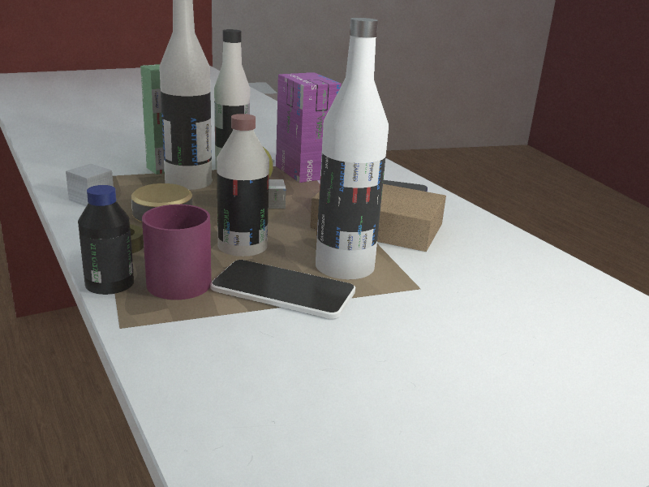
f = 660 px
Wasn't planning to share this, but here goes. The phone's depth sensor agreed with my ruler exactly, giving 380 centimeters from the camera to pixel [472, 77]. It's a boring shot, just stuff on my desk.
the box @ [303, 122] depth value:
107.3 centimeters
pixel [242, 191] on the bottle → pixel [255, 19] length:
270.3 centimeters
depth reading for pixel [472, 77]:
380 centimeters
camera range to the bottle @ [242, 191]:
81.7 centimeters
